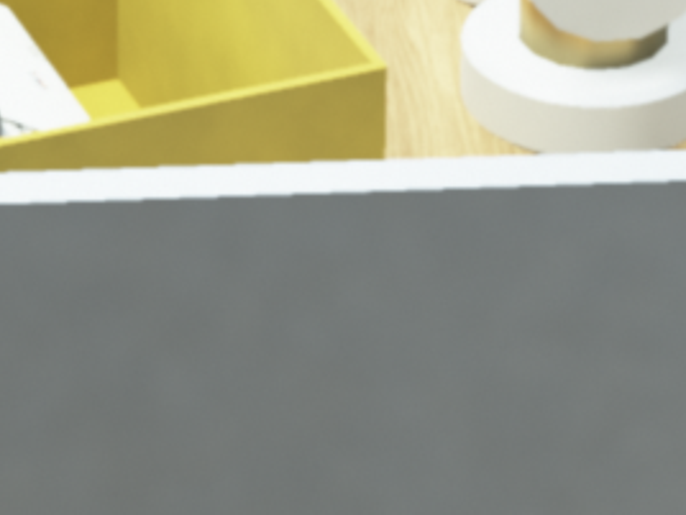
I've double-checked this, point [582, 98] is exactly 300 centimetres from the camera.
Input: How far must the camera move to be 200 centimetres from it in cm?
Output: 100 centimetres.
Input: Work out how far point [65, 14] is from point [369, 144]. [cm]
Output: About 34 centimetres.
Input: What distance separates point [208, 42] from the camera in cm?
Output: About 293 centimetres.
